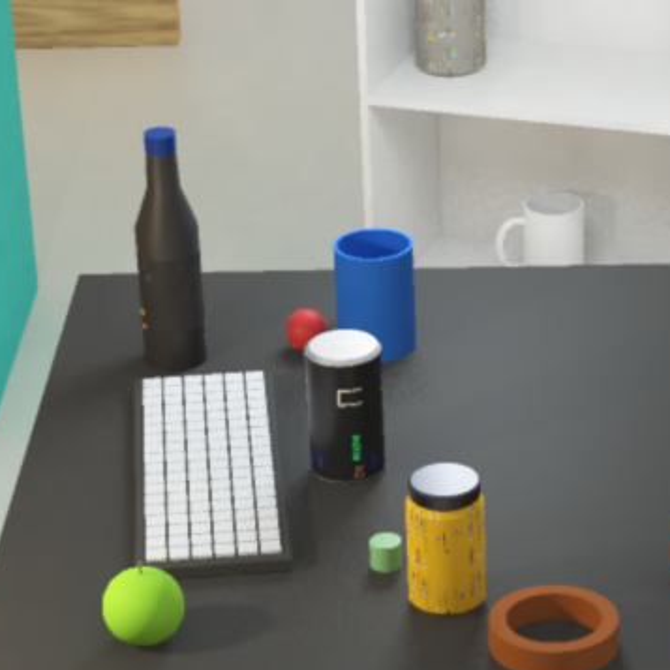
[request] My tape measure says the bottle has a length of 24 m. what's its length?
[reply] I think there's been a mix-up: it looks like 24 cm, not 24 m.
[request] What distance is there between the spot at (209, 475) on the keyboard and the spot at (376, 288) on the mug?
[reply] roughly 29 cm
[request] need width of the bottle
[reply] roughly 6 cm
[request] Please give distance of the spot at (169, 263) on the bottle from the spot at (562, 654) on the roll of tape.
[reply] roughly 66 cm
